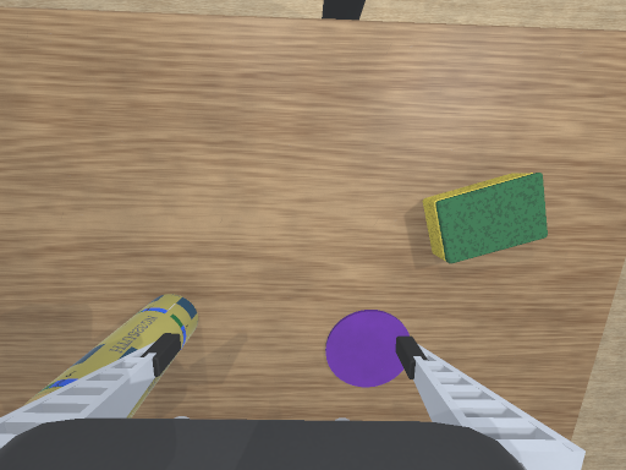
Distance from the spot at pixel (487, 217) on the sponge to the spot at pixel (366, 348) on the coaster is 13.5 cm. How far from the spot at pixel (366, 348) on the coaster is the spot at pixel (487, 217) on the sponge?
13.5 cm
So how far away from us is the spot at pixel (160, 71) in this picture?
17.1 cm
